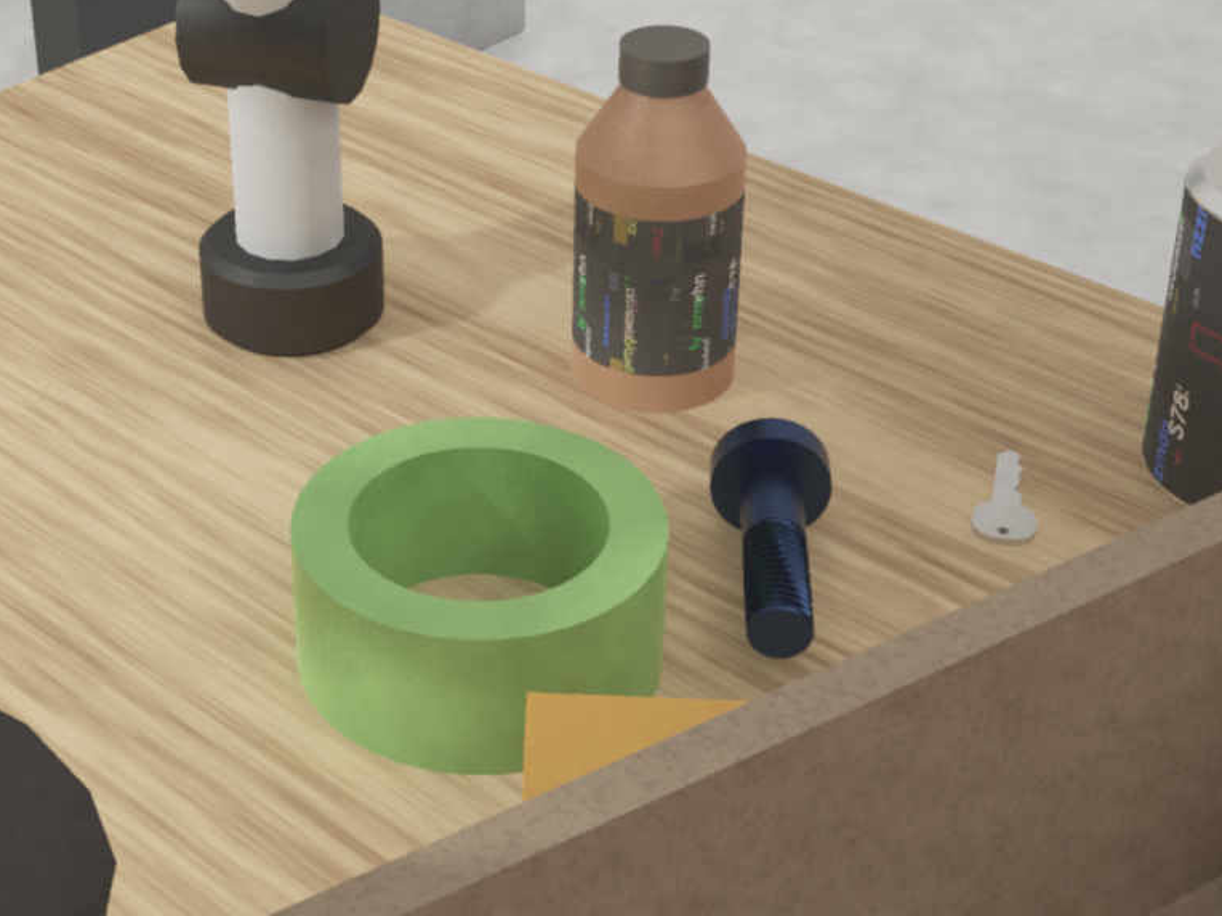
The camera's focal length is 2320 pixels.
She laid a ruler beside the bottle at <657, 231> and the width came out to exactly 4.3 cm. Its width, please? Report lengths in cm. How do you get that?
Physical size: about 4.3 cm (from the question)
Answer: 4.3 cm
